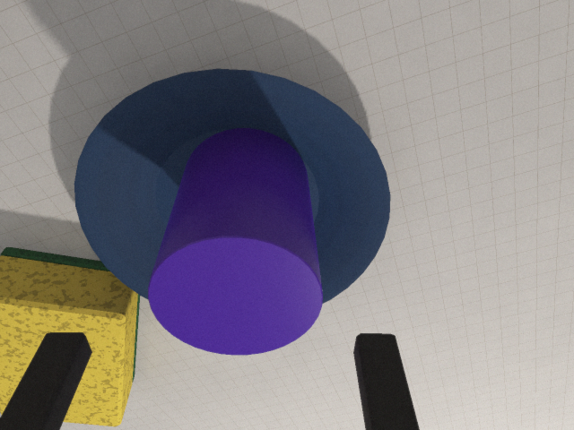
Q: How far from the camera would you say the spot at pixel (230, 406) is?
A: 33 centimetres
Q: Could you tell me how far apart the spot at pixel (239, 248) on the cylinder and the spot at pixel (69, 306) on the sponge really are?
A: 13 centimetres
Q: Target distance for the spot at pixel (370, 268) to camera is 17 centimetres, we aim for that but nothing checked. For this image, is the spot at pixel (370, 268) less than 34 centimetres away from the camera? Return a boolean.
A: true
